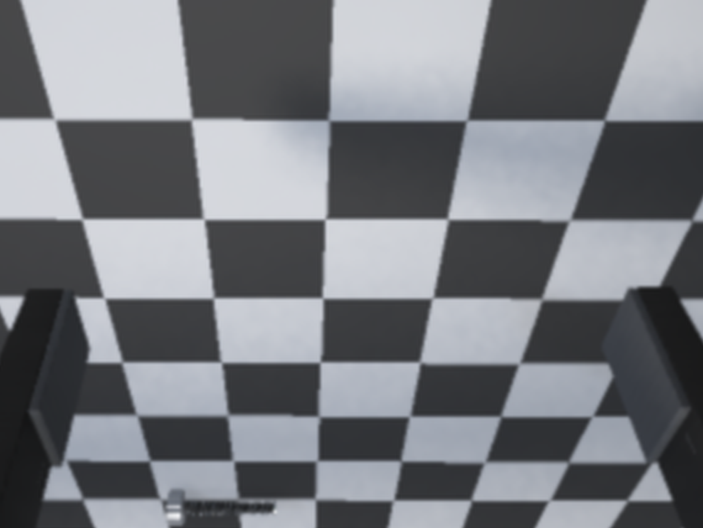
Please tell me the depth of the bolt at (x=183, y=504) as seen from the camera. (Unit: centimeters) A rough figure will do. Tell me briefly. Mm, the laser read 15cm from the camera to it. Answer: 15cm from the camera.
